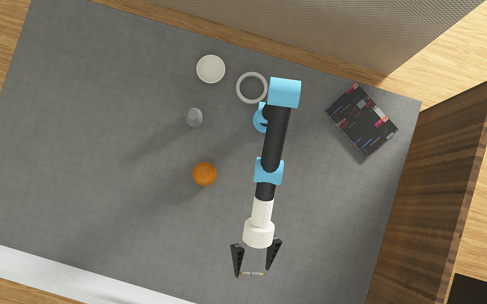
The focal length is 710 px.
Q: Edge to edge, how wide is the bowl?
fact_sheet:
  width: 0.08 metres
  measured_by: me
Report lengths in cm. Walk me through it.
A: Real span = 8.0 cm (as stated)
No estimate is needed, so the answer is 8.0 cm.
